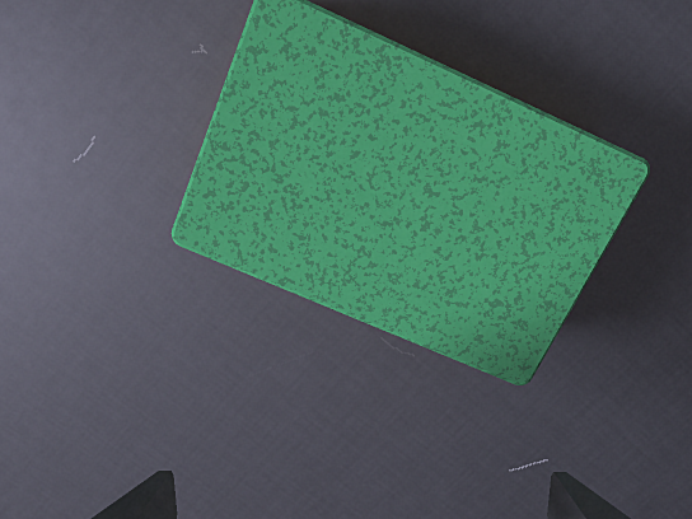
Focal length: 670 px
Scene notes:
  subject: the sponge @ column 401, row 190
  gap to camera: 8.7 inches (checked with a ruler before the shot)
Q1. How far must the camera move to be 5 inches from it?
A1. 3.7 inches

